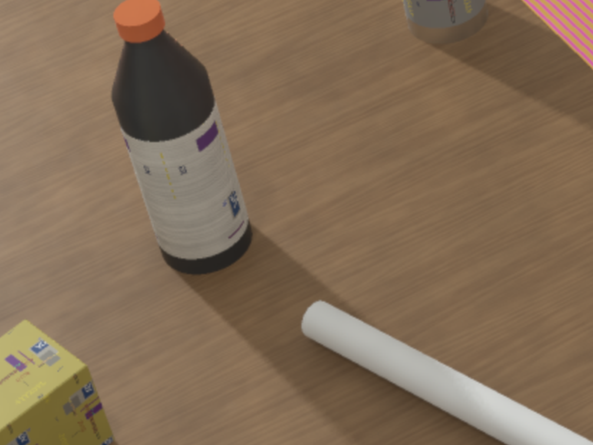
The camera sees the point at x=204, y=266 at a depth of 1.5 meters.
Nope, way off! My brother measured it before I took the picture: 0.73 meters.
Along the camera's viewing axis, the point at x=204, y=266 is 0.73 meters out.
